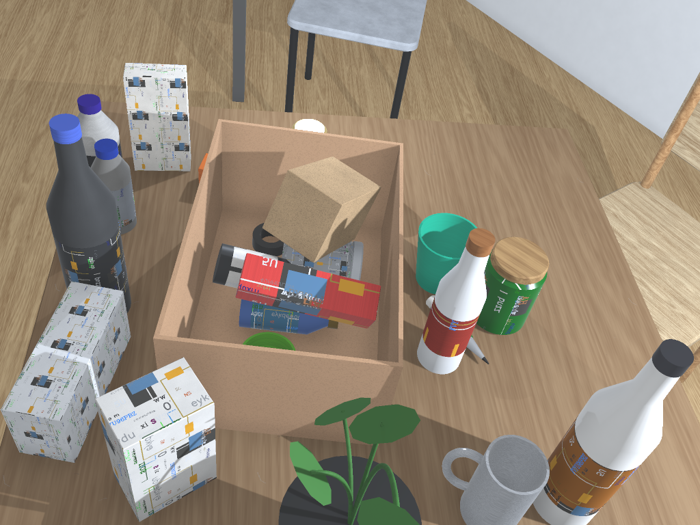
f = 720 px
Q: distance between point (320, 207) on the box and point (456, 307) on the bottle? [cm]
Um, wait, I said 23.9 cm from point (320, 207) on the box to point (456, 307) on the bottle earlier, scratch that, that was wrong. 20.3 cm
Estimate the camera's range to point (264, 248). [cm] 104.4 cm
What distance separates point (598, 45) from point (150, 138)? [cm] 247.6 cm
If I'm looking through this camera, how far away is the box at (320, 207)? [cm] 86.6 cm
